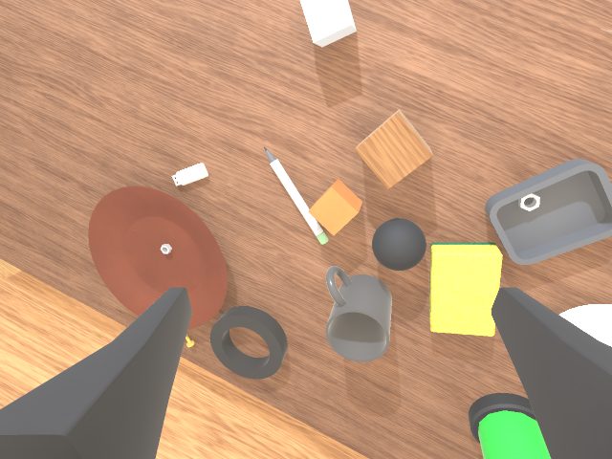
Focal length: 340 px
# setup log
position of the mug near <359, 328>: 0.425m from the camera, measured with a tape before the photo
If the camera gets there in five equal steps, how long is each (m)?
It works out to 0.085 meters.
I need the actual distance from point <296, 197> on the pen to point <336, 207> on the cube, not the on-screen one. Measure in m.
I get 0.059 meters.
